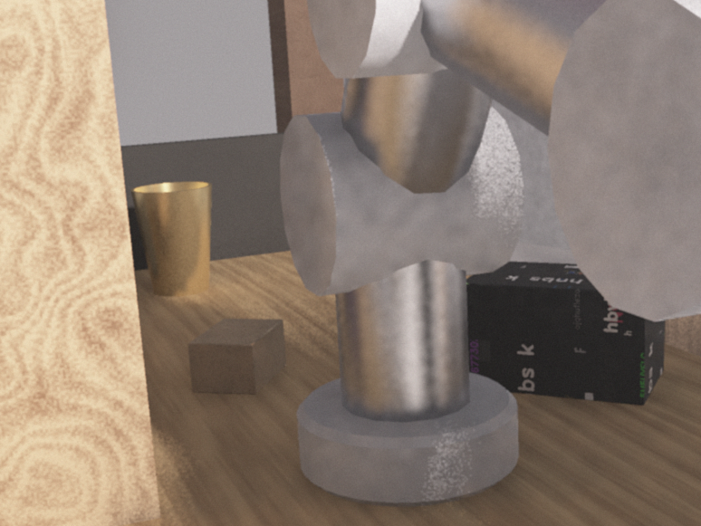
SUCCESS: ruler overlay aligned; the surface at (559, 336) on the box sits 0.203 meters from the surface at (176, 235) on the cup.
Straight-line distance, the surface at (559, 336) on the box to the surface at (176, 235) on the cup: 0.203 meters.
